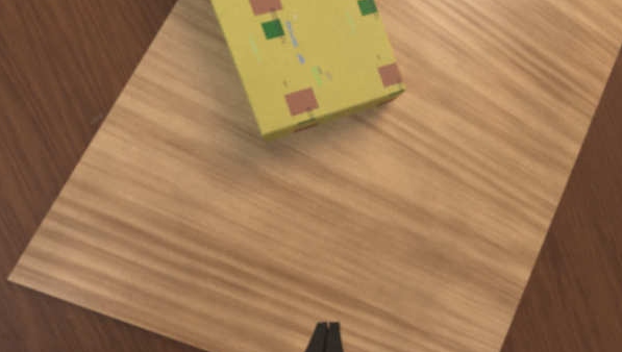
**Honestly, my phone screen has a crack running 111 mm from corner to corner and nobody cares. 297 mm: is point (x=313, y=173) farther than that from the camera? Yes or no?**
no

